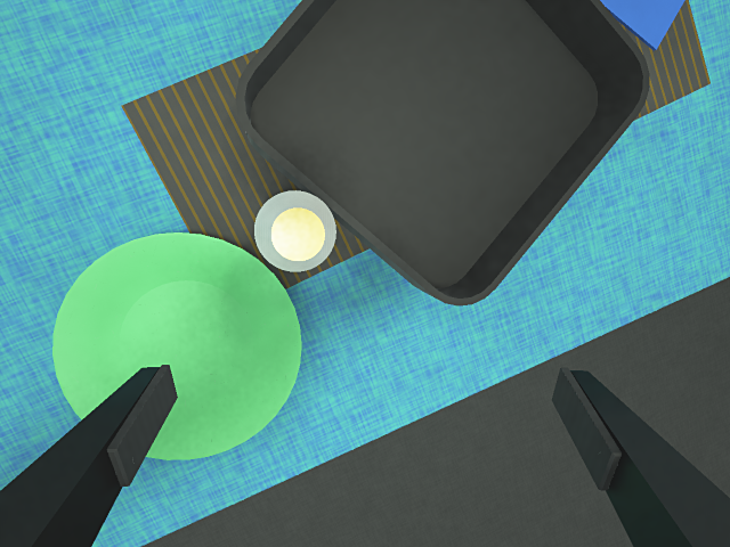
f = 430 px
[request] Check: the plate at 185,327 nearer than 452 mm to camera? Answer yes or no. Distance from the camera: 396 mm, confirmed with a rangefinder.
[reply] yes
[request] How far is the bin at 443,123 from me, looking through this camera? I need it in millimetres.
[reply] 417 mm
